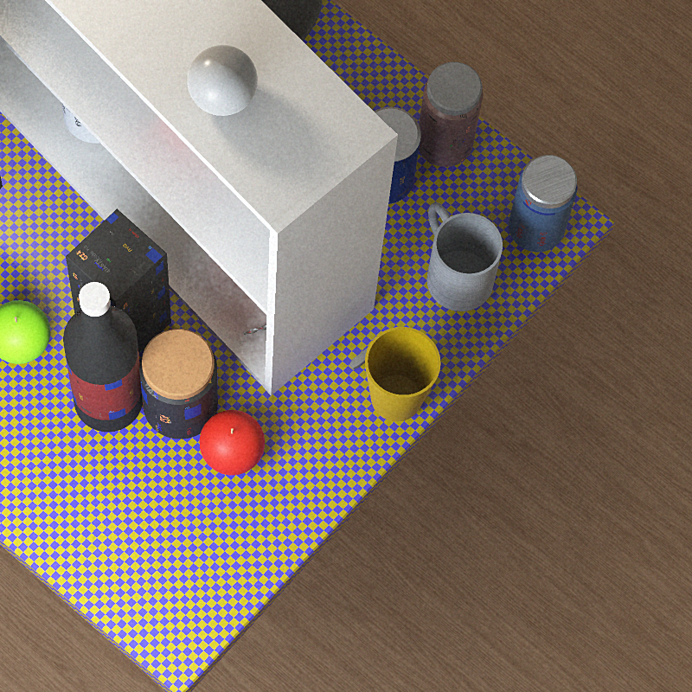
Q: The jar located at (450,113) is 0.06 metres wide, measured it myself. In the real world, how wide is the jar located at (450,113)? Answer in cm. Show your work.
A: Actual size ~ 6.0 cm (given)
There's nothing to calculate: the width is 6.0 cm.
